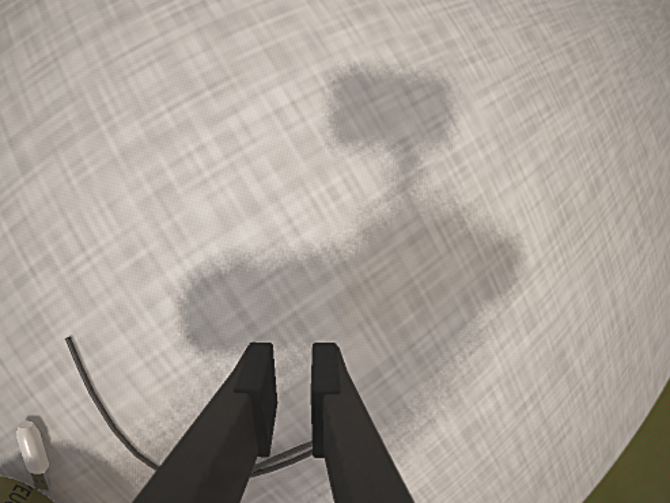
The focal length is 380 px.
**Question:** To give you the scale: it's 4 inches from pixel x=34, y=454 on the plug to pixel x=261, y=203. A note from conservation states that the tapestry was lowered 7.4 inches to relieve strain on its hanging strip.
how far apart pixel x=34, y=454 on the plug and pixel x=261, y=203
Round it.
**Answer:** 4 inches

